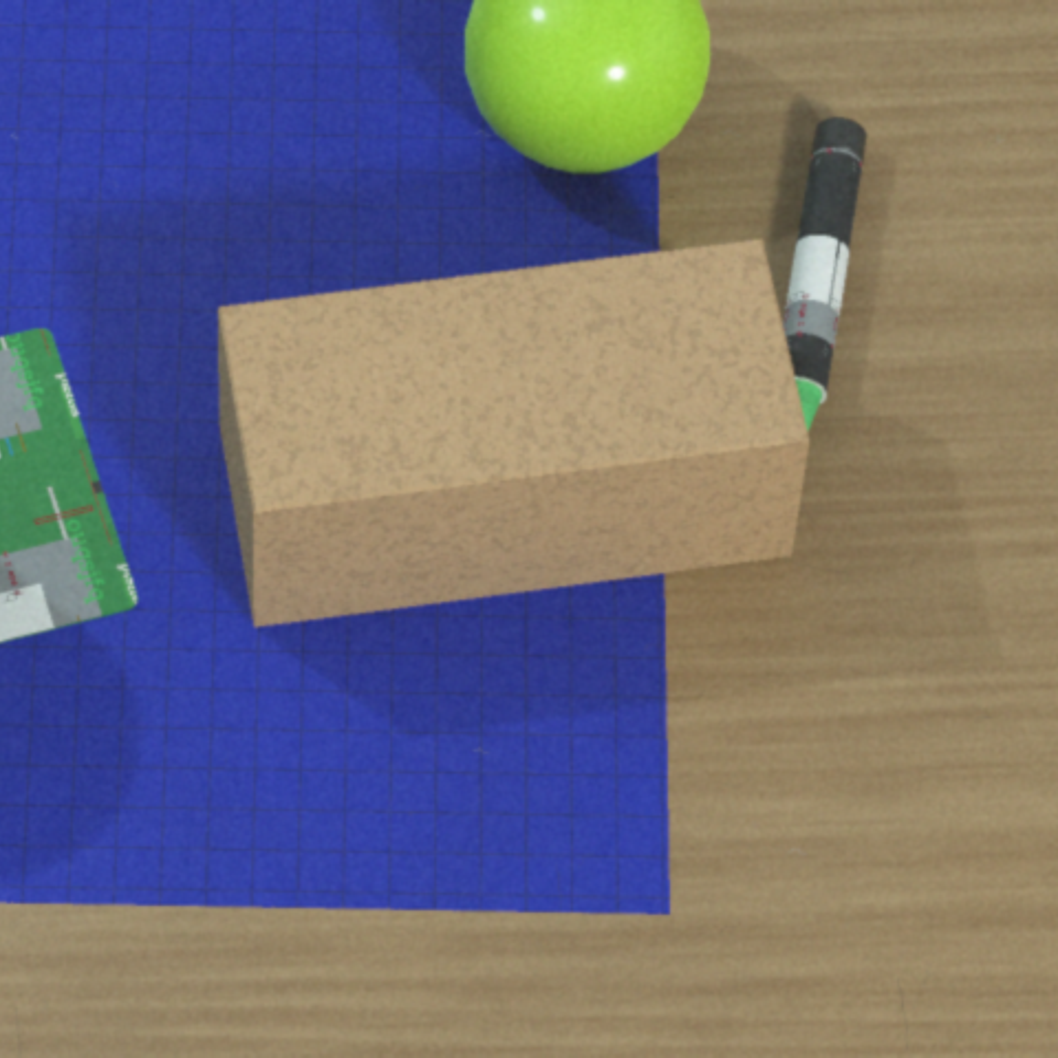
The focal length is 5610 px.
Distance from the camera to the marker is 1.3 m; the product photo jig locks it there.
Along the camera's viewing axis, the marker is 1.3 m out.
